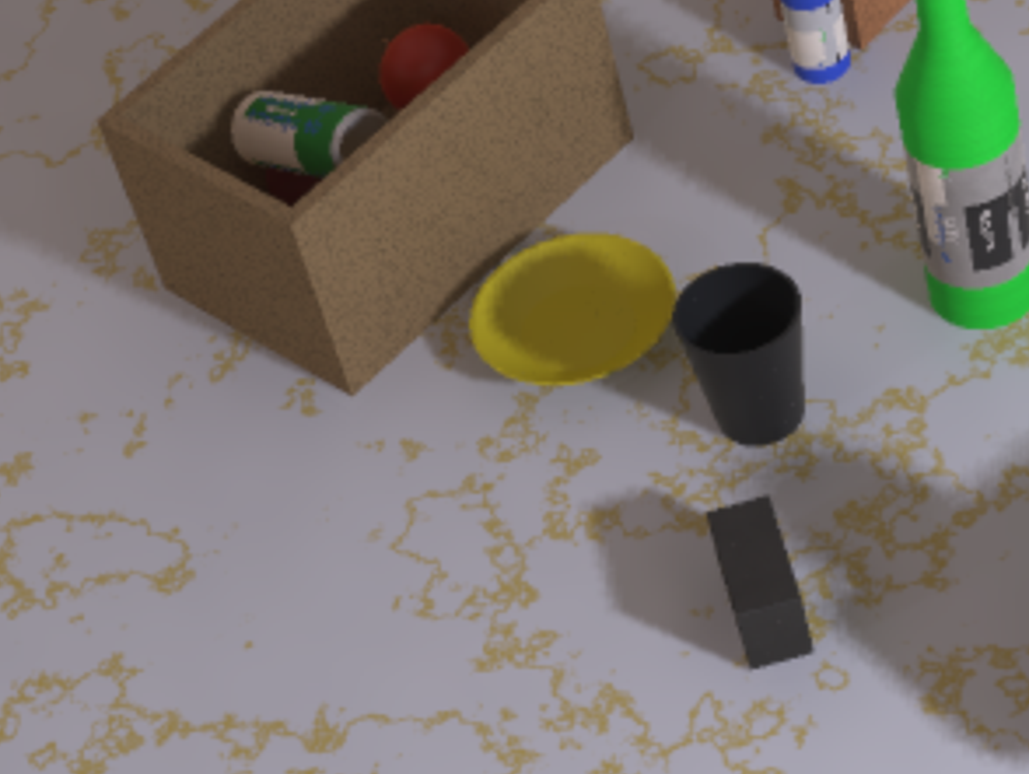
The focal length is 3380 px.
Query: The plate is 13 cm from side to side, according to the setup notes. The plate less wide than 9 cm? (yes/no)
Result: no
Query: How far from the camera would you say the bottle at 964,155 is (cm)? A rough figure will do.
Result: 202 cm
